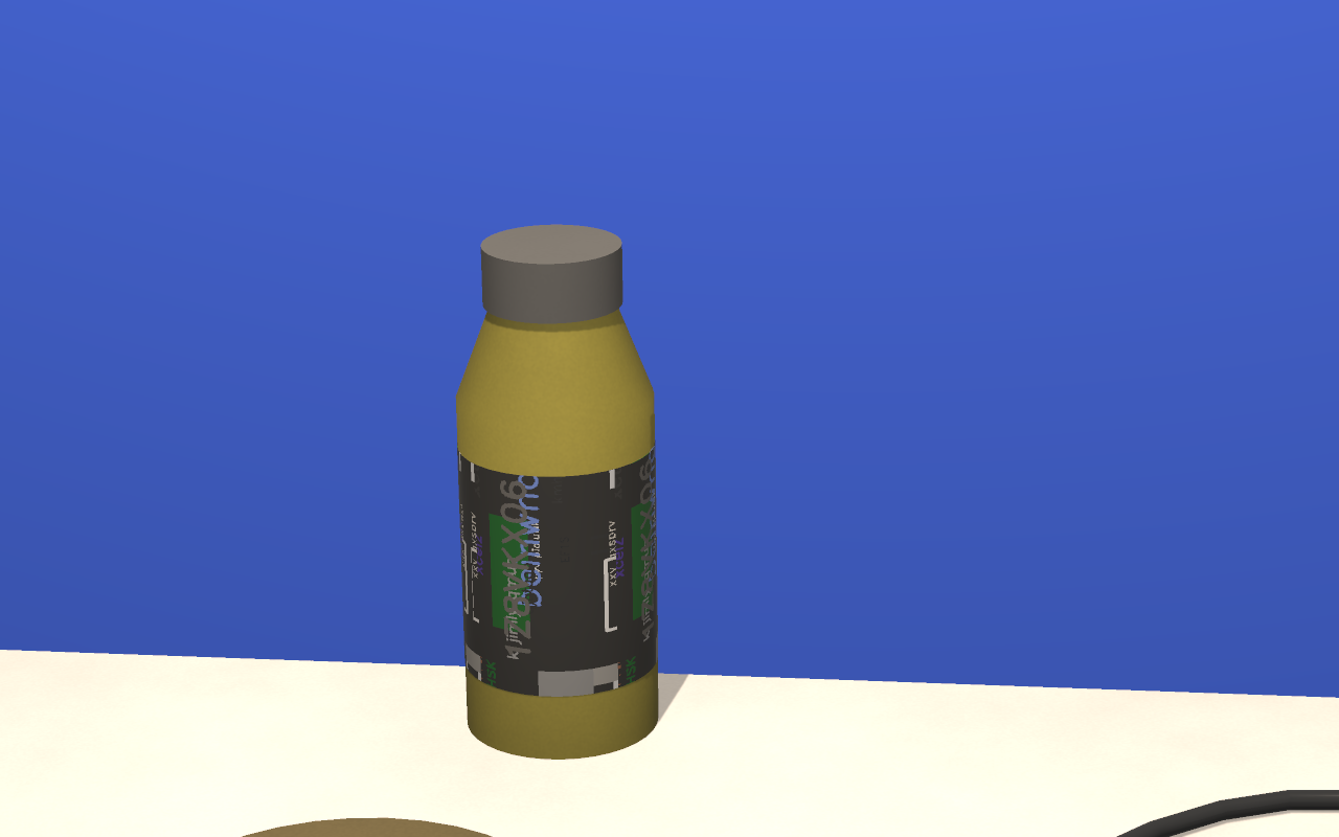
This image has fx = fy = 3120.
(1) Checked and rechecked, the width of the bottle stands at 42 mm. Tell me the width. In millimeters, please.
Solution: 42 mm
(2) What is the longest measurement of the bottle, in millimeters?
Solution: 116 mm.
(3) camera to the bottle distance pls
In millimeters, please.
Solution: The camera is 658 mm from the bottle.
